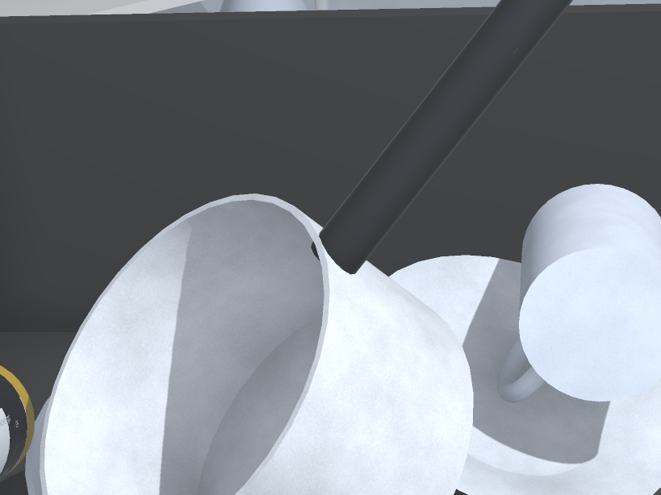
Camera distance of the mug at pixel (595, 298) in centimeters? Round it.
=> approximately 97 centimetres
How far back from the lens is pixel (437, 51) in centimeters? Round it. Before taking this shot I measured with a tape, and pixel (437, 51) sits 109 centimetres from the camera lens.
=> 109 centimetres
